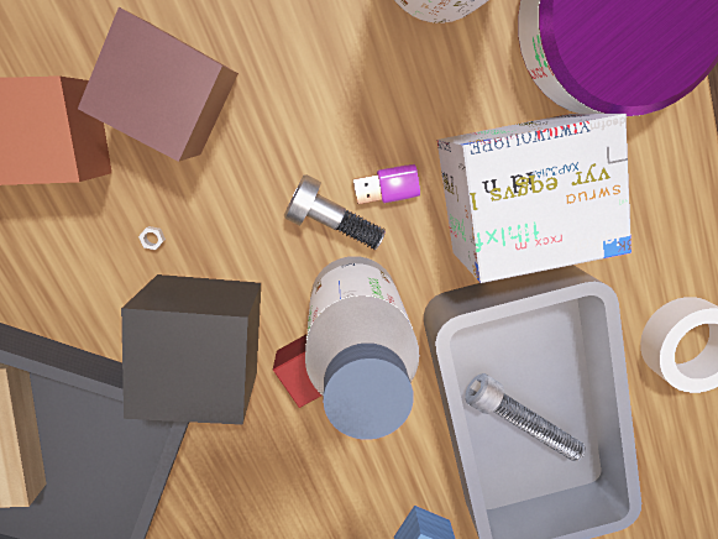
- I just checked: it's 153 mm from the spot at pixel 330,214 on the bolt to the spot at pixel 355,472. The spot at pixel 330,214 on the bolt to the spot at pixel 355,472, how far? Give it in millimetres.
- 153 mm
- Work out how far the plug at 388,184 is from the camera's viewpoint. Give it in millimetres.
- about 263 mm
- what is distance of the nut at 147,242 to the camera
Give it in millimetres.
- about 272 mm
